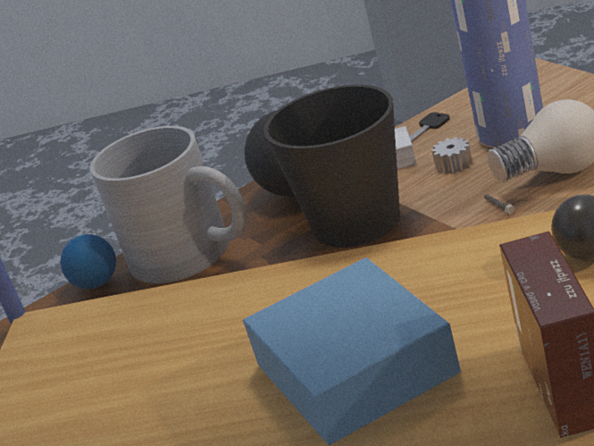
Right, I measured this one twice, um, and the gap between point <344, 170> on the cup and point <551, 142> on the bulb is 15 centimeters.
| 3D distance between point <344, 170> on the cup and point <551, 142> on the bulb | 15 centimeters |
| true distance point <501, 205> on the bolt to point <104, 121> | 291 centimeters |
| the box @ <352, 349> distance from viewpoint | 62 centimeters |
